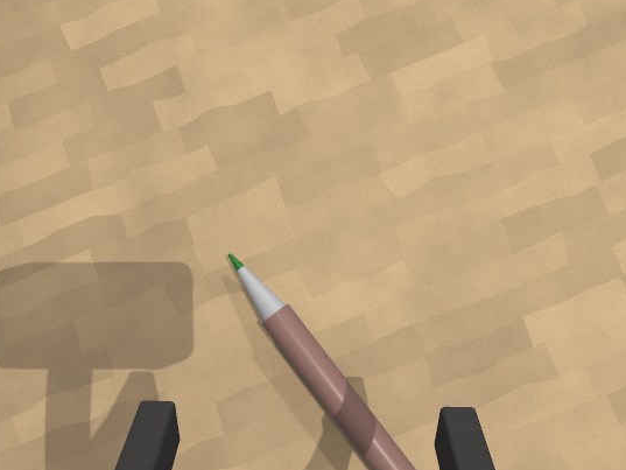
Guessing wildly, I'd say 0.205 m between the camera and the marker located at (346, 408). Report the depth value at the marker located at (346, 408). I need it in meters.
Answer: Its depth is about 0.202 m.
